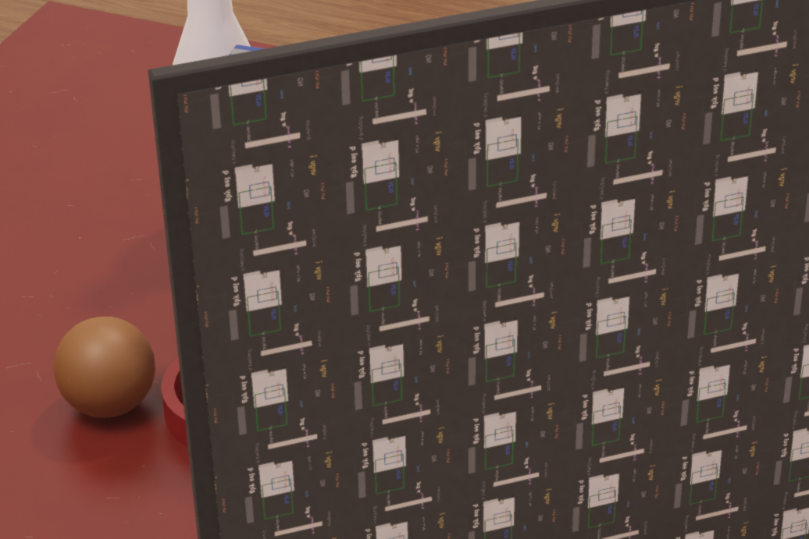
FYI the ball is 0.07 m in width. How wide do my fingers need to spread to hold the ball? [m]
0.07 m
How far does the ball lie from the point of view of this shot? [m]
1.39 m
